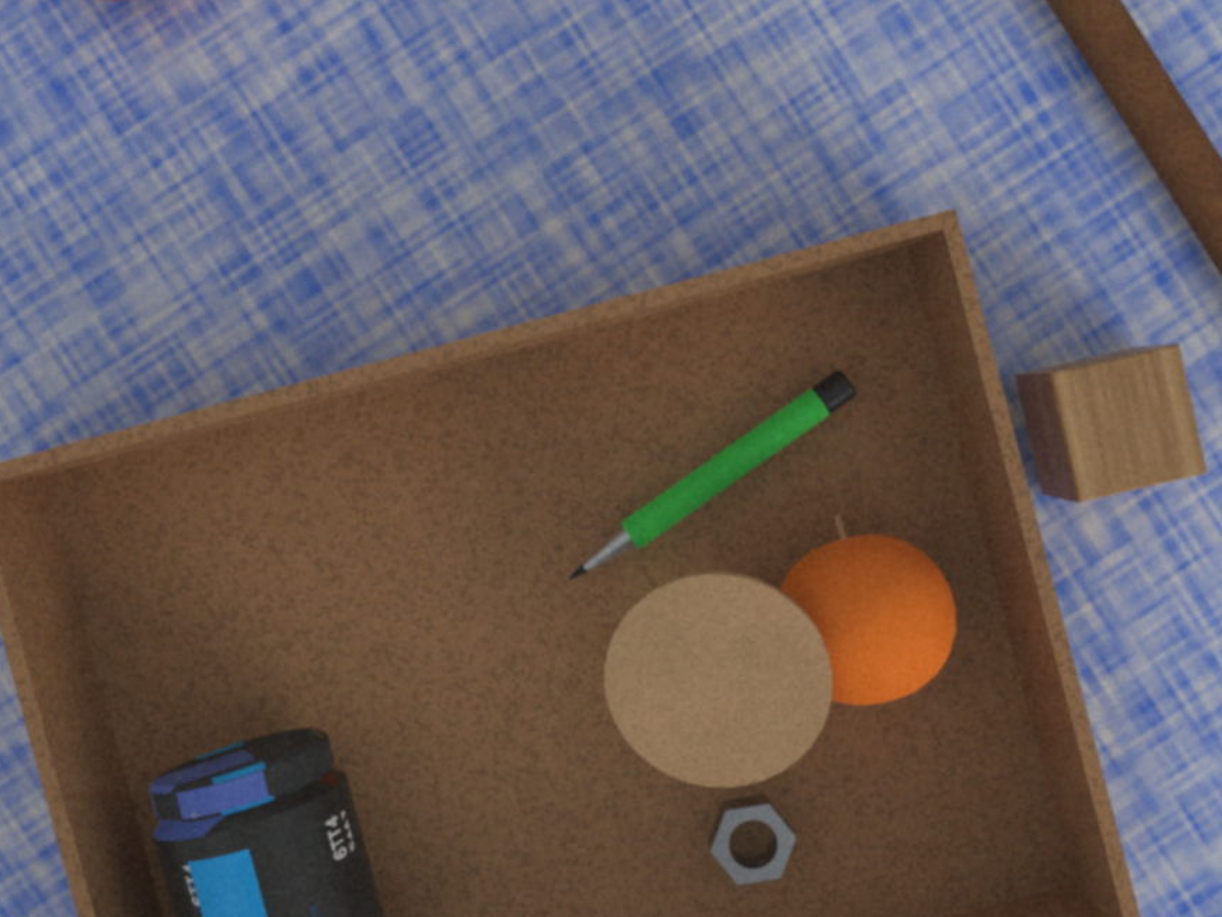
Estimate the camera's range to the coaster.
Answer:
617 mm.
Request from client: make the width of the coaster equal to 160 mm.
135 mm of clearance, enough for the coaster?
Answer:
Yes.
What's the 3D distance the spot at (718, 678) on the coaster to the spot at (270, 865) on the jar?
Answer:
188 mm.
